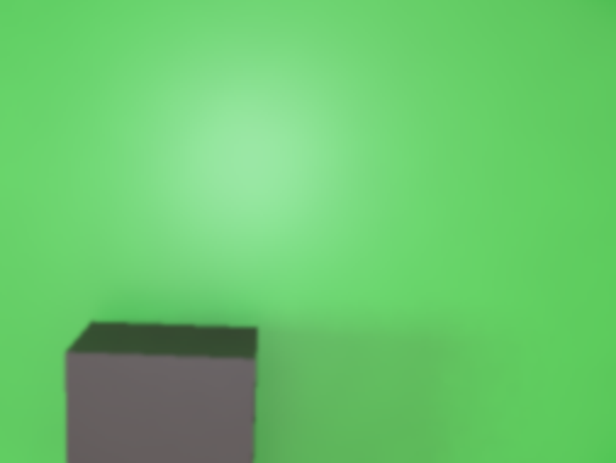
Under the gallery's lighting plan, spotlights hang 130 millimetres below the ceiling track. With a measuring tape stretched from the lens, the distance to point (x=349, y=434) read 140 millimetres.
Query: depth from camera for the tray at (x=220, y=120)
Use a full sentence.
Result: The camera sees the tray at (x=220, y=120) at a depth of 130 millimetres.
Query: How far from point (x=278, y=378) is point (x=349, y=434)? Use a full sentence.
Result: Point (x=349, y=434) and point (x=278, y=378) are 17 millimetres apart.
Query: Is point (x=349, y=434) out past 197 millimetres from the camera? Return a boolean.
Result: false
